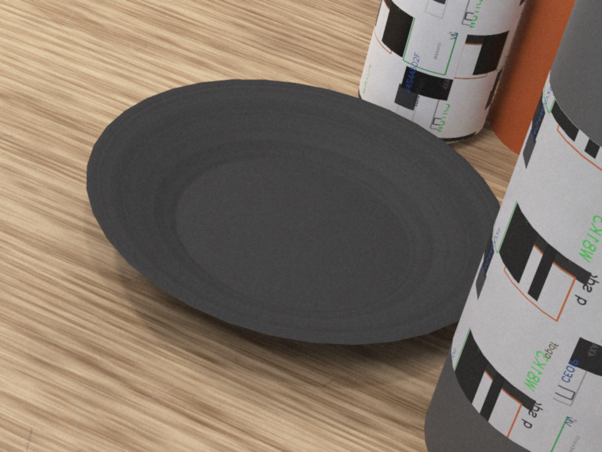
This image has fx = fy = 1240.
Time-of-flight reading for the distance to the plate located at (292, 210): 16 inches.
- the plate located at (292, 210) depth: 16 inches
